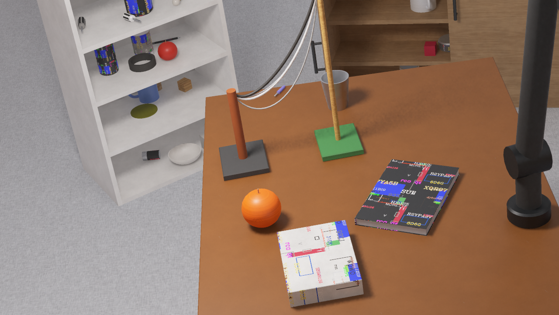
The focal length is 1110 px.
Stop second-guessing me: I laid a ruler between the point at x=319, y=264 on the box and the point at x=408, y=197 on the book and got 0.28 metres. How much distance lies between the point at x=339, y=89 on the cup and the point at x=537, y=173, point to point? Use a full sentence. The Euclidean distance from the point at x=339, y=89 on the cup to the point at x=537, y=173 measures 0.62 metres.
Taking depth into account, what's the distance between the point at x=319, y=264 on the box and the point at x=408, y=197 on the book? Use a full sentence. The distance from the point at x=319, y=264 on the box to the point at x=408, y=197 on the book is 0.28 metres.
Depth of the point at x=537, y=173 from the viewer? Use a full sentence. The scene depth at the point at x=537, y=173 is 2.1 metres.
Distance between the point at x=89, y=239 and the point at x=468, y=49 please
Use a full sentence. Measured point to point, the point at x=89, y=239 and the point at x=468, y=49 are 1.44 metres apart.
